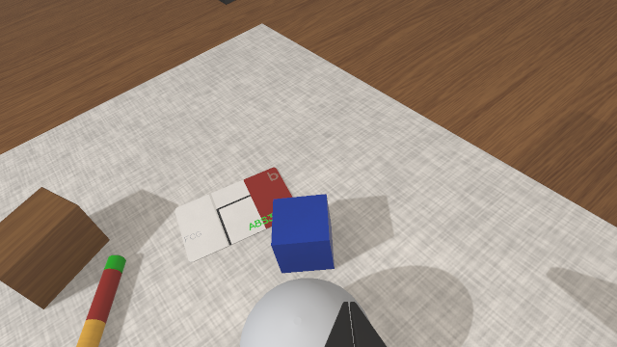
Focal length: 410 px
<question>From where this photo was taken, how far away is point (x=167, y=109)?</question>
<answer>15.9 in</answer>
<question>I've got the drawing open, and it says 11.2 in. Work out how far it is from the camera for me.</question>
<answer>11.2 in</answer>
